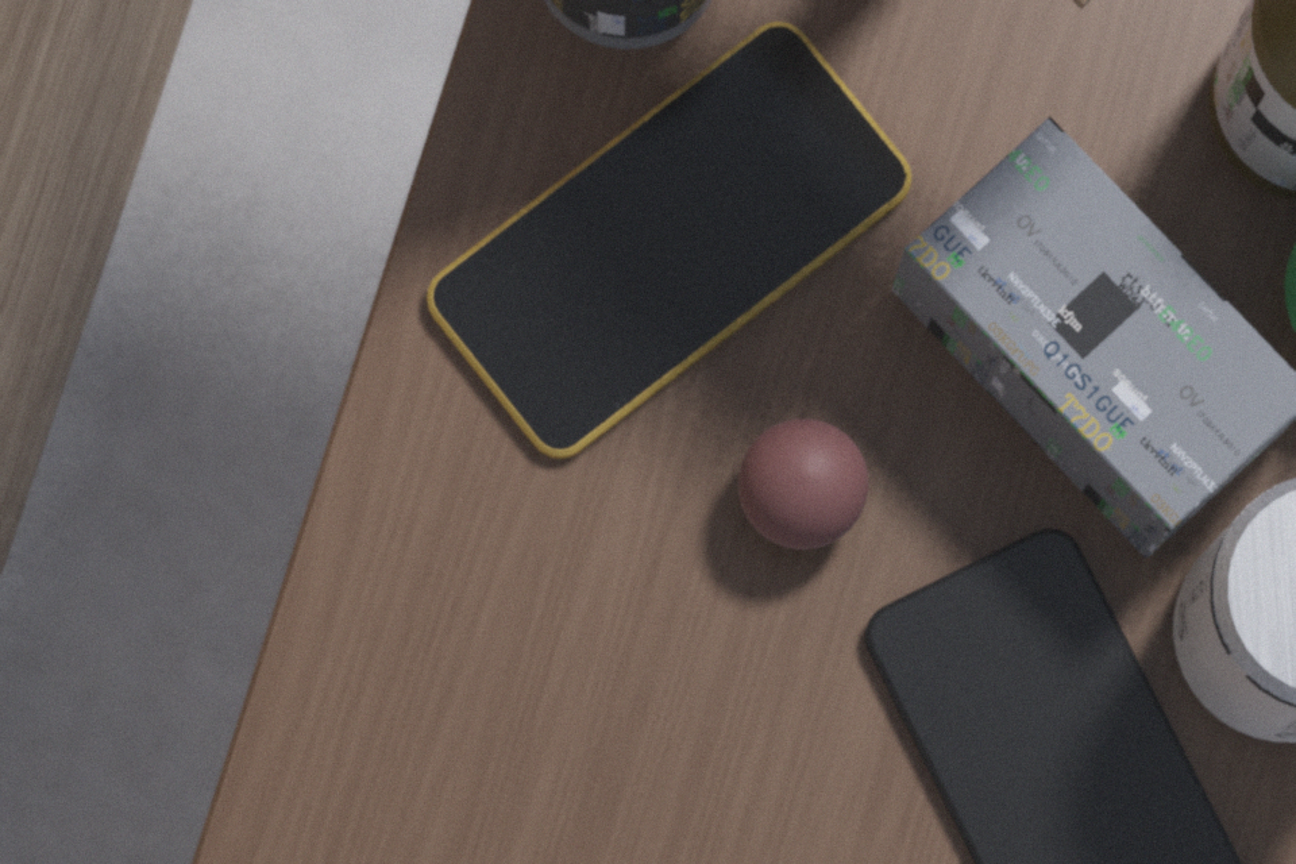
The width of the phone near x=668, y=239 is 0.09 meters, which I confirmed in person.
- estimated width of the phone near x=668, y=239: 0.09 meters.
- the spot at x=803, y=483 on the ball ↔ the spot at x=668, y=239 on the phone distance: 0.12 meters.
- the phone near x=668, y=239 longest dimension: 0.19 meters.
